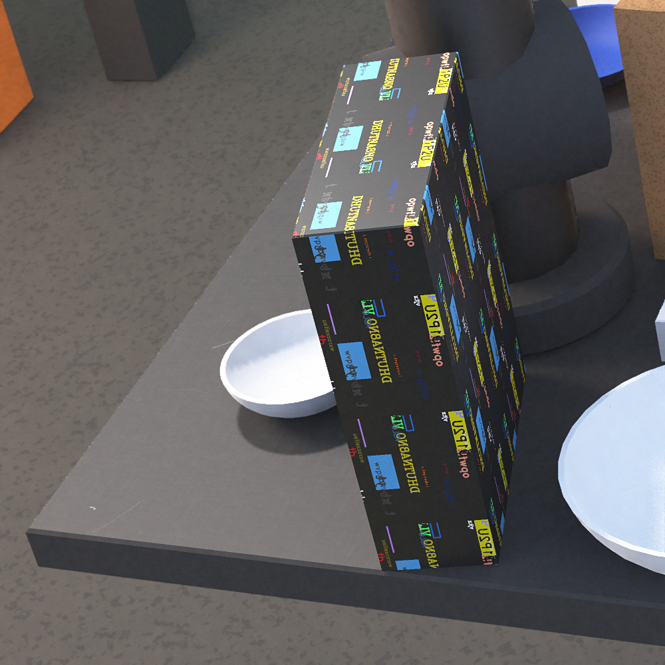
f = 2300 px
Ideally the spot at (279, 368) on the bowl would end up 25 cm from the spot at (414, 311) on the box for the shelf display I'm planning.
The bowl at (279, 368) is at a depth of 136.4 cm.
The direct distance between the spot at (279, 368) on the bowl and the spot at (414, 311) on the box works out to 27.7 cm.
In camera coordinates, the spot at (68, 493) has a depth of 131.7 cm.
